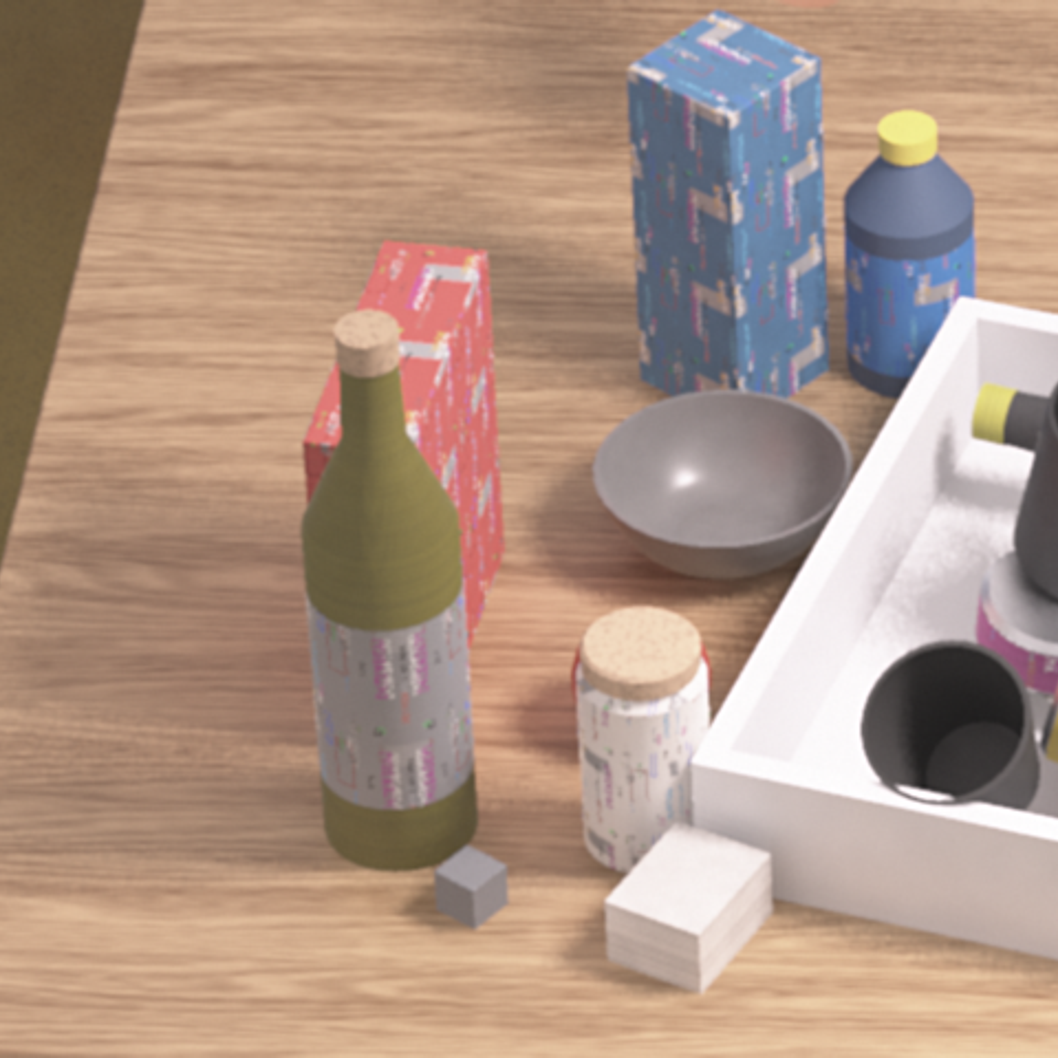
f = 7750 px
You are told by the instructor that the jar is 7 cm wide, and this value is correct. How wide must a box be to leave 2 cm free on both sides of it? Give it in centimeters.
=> 11 cm
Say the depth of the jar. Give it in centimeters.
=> ~430 cm
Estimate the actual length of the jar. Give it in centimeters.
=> ~14 cm
